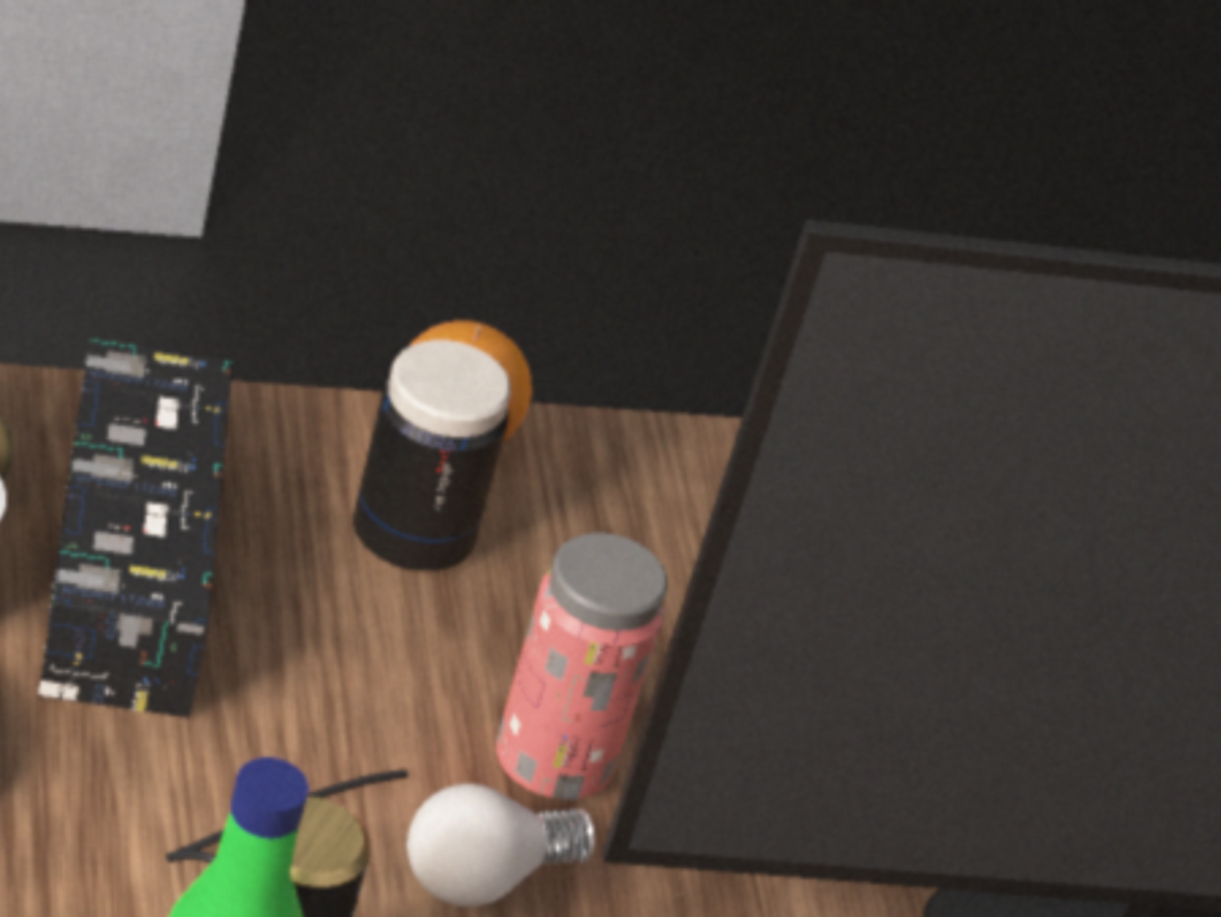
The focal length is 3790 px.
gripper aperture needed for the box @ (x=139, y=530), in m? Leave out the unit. 0.08
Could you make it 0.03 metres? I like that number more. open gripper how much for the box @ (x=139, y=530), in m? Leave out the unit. 0.08
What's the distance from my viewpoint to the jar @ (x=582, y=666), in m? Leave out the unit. 1.82
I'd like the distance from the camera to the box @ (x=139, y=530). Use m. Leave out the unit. 1.88
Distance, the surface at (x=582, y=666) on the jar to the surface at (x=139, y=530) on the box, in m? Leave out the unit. 0.23
